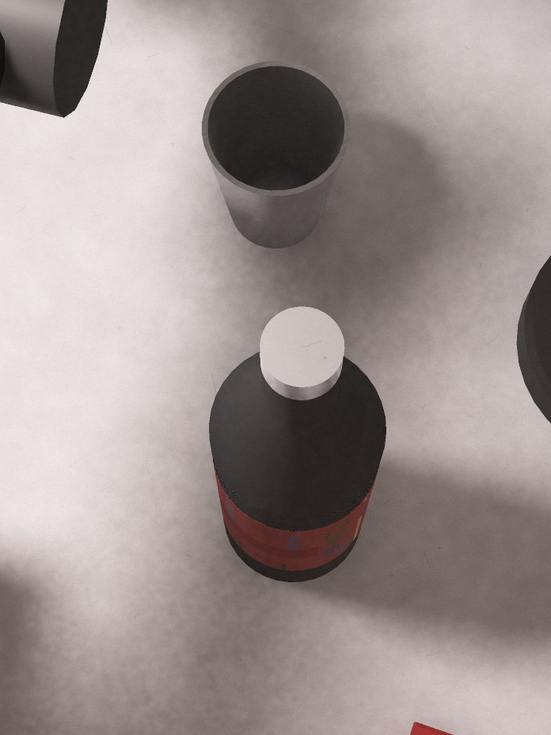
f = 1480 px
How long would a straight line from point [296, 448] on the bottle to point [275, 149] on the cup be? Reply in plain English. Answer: Taking depth into account, point [296, 448] on the bottle and point [275, 149] on the cup are 308 mm apart.
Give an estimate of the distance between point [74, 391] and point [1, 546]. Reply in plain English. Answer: A straight line from point [74, 391] to point [1, 546] would be 95 mm long.
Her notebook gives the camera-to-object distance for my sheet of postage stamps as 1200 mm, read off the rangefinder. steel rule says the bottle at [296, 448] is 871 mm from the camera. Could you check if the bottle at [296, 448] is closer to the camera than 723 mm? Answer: no
